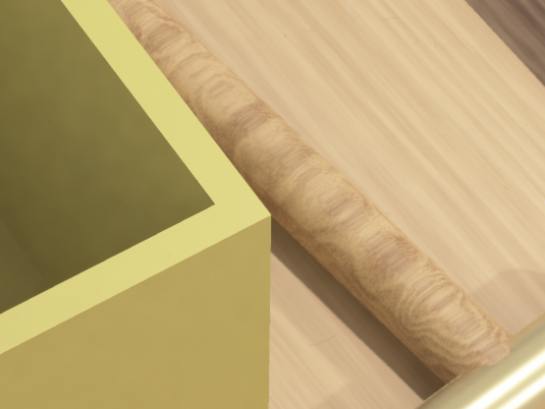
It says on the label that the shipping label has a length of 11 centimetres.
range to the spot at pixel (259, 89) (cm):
118
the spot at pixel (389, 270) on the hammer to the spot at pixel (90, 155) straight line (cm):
13
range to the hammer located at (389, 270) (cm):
111
